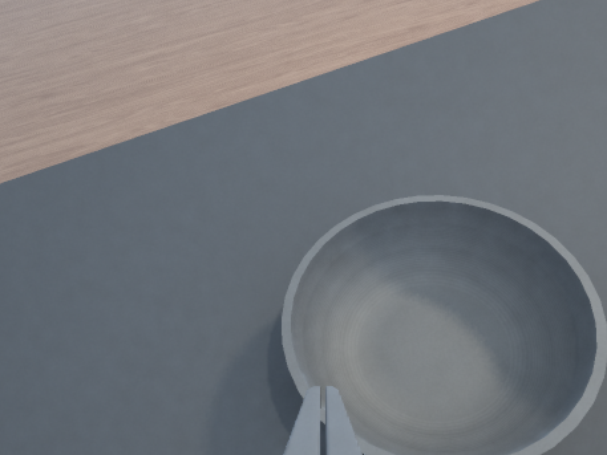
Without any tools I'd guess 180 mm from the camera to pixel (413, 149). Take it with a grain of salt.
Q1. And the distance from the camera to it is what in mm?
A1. 243 mm

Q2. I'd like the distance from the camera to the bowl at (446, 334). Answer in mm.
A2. 173 mm

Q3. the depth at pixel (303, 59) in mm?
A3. 1523 mm

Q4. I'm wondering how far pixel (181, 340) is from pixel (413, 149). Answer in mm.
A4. 140 mm

